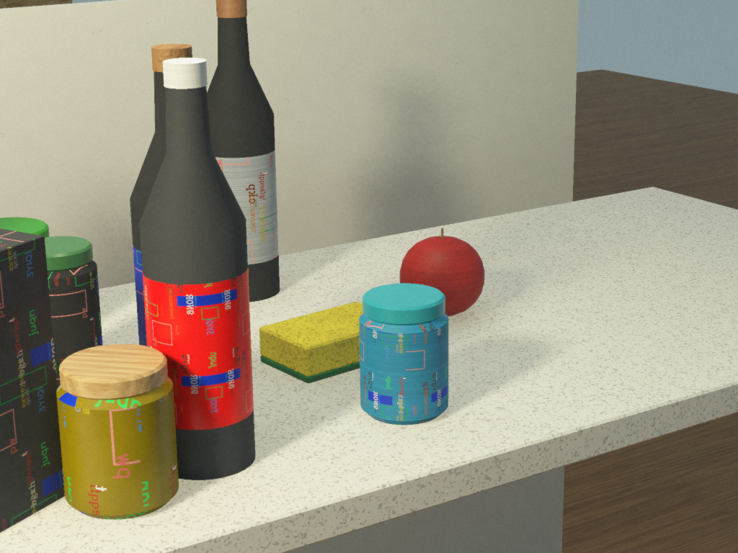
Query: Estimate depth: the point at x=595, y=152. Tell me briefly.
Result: Around 5341 mm.
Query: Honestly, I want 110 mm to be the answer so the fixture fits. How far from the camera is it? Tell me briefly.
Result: 5341 mm.
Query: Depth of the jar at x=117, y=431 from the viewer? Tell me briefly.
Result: 936 mm or so.
